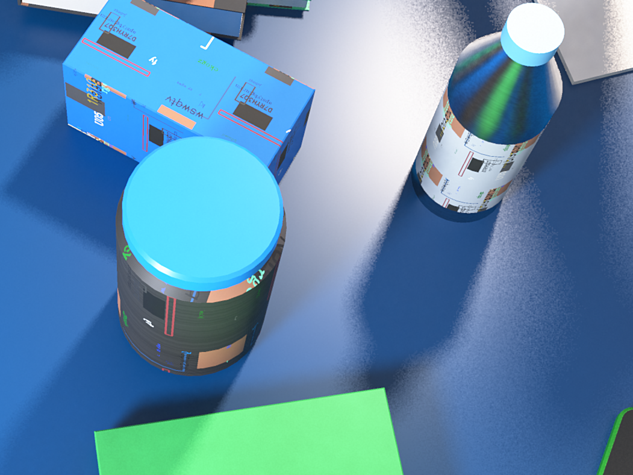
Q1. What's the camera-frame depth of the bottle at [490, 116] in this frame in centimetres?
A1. 72 centimetres

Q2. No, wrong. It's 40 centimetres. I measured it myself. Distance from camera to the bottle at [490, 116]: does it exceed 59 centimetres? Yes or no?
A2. no

